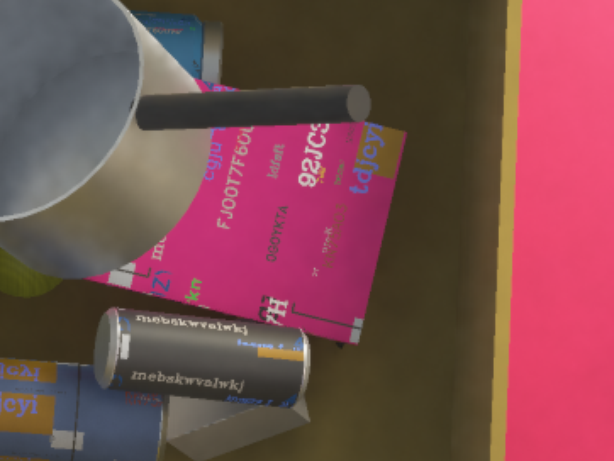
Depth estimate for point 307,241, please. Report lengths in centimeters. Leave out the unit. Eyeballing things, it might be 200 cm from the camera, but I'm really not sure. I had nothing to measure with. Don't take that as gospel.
197
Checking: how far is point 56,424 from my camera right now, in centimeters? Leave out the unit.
190
